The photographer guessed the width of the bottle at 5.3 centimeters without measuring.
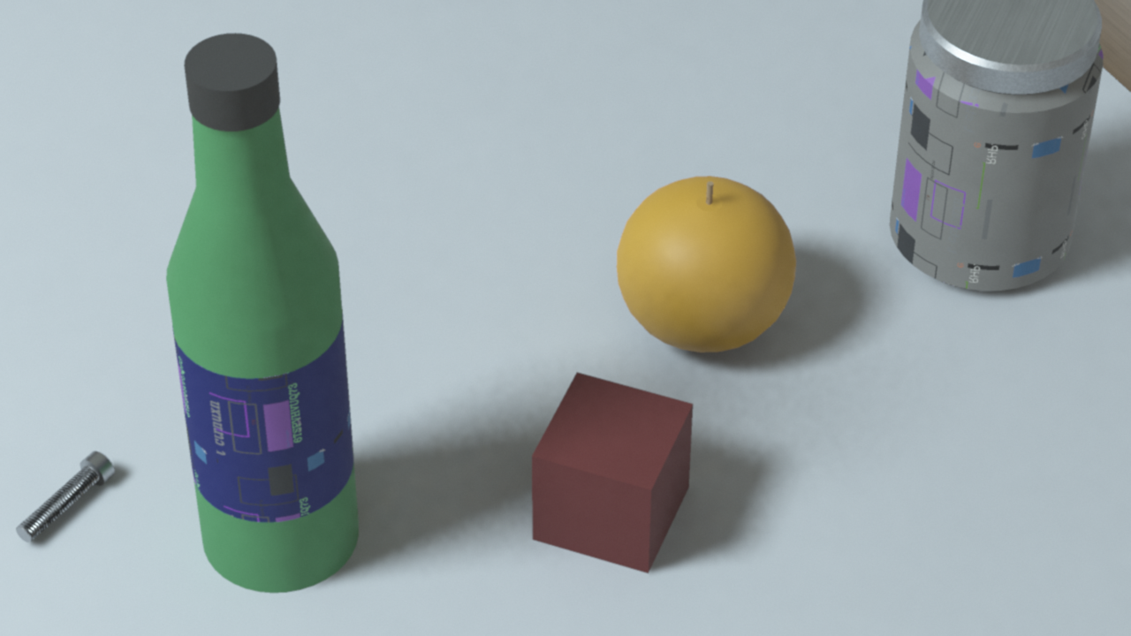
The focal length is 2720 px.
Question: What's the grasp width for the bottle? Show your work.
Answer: Distance from the camera ≈ 94.4 cm
Edge pixels: (172, 319), (341, 306)
Apparent size = √((341 − 172)² + (319 − 306)²) = 169 px
Actual size = distance from the camera × apparent size / focal length = 94.4 × 169 / 2720 = 5.9 cm
